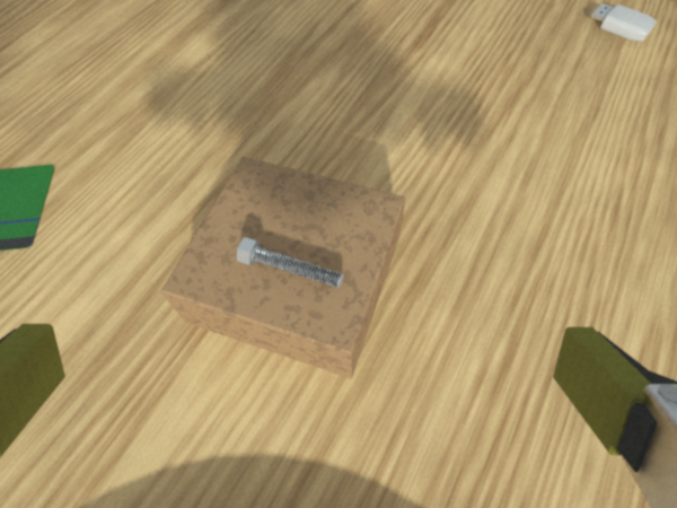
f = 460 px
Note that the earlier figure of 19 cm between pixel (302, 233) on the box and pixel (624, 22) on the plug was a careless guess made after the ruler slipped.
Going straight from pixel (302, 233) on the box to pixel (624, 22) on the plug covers 25.8 cm.
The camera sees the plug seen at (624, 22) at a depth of 28.5 cm.
